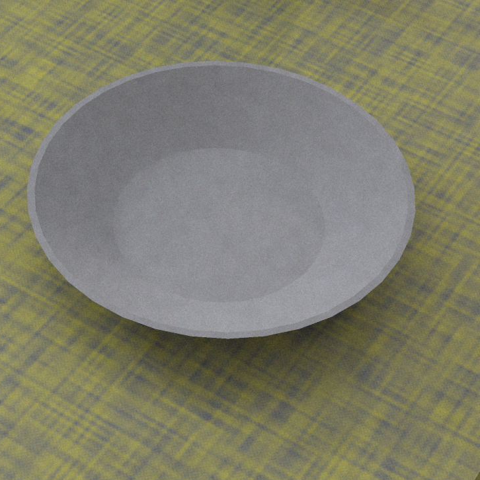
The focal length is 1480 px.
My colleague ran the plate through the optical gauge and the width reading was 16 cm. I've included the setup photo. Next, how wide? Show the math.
Physical span = 16.0 cm (from the question)
There's nothing to calculate: the width is 16.0 cm.
